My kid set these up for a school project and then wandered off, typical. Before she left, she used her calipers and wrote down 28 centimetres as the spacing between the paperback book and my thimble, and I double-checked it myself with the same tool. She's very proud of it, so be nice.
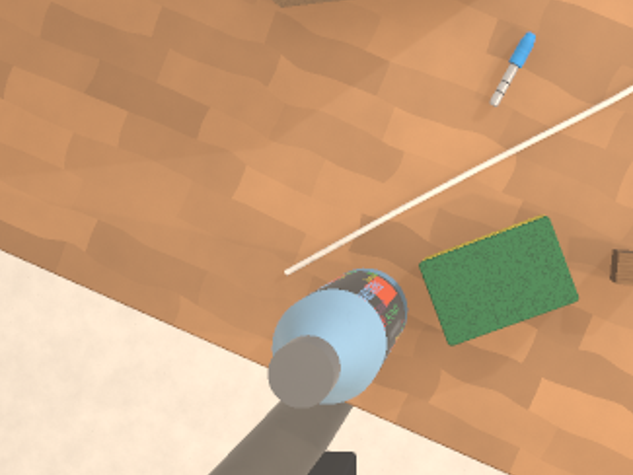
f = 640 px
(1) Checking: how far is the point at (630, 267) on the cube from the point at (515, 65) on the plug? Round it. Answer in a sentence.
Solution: In the real scene, the point at (630, 267) on the cube and the point at (515, 65) on the plug are separated by 15 centimetres, point to point.
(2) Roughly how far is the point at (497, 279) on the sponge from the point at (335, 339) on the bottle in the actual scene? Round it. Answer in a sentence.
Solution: In the real scene, the point at (497, 279) on the sponge and the point at (335, 339) on the bottle are separated by 13 centimetres, point to point.
